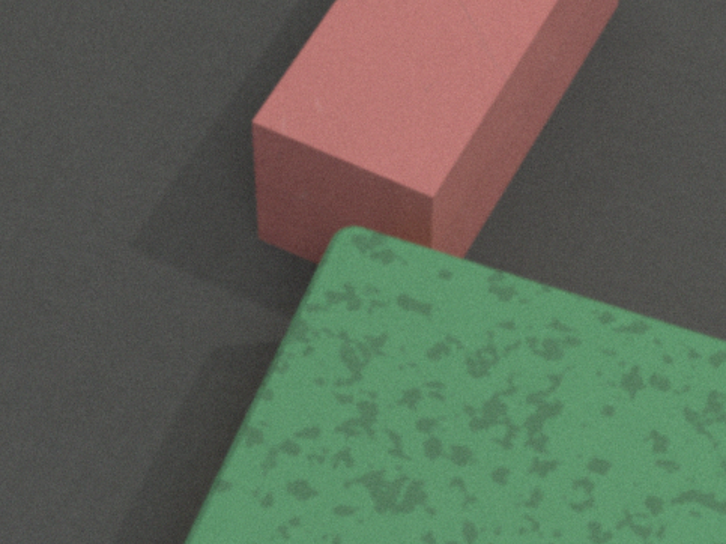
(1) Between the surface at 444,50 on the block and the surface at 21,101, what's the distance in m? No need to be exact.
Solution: roughly 0.07m
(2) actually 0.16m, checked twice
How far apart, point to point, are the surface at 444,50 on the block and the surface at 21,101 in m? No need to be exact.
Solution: 0.16m
